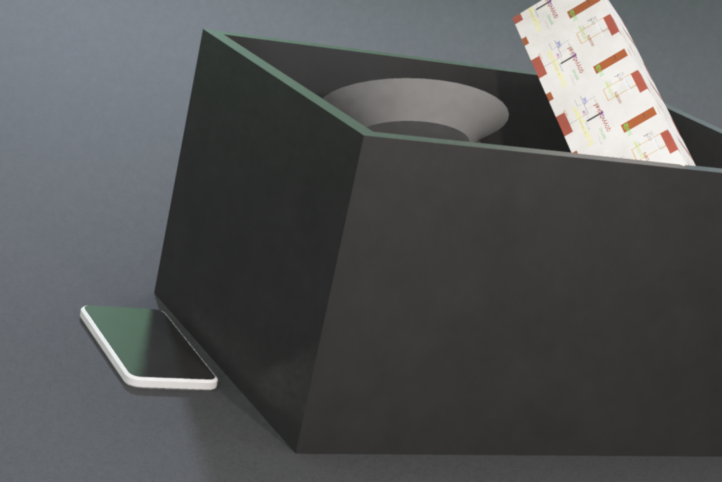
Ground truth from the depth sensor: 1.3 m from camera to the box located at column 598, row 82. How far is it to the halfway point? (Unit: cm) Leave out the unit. 65
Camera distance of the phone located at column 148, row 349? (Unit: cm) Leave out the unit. 126
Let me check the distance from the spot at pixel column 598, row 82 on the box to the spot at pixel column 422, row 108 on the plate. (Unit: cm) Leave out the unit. 13.8
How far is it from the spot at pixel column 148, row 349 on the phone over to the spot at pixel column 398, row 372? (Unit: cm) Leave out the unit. 20.7
